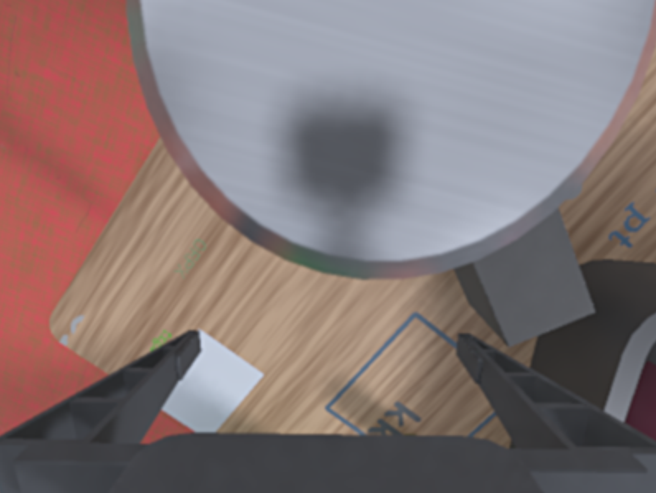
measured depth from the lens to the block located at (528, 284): 12.9 centimeters
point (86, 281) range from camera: 18.3 centimeters
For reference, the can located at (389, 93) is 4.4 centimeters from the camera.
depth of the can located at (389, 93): 4.4 centimeters
